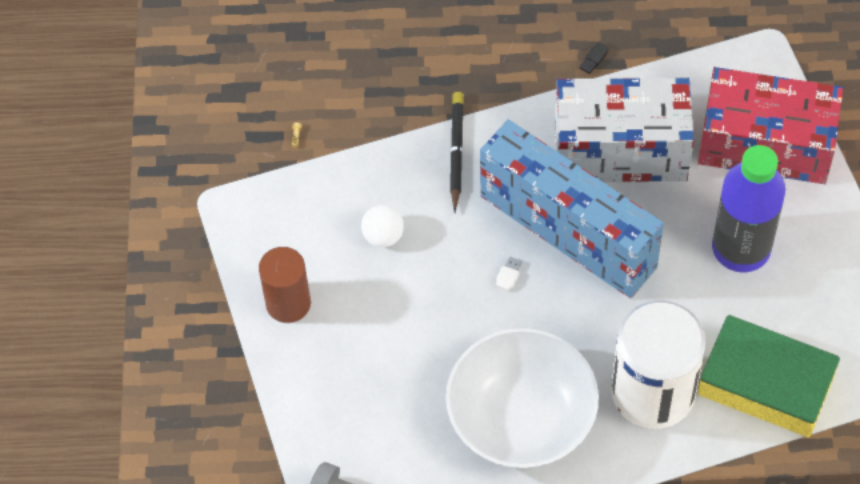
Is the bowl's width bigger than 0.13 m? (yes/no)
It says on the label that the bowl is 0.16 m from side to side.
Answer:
yes
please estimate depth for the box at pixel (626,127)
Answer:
The distance between the lens and the box at pixel (626,127) is 2.46 m.
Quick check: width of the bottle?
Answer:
The bottle measures 0.07 m across.
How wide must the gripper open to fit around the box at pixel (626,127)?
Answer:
The width across the box at pixel (626,127) works out to 0.16 m.
